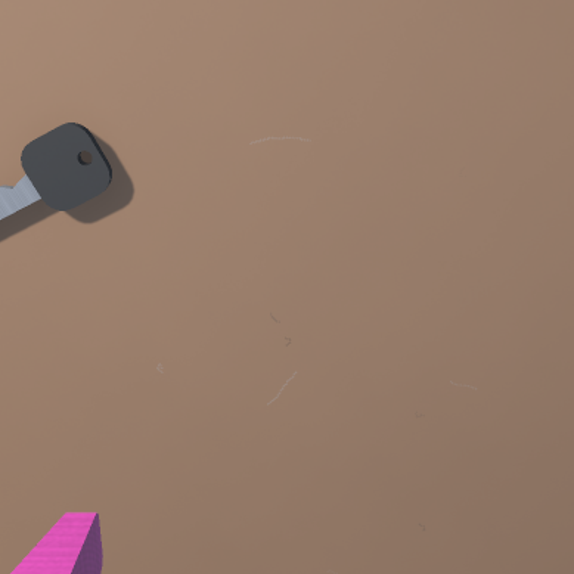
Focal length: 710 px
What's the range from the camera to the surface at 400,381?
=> 21.8 cm.
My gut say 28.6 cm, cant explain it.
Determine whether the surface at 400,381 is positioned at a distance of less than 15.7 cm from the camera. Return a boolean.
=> False
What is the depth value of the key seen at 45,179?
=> 18.9 cm.
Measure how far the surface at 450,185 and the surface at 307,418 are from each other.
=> 8.3 cm.
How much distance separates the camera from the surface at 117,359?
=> 21.3 cm.
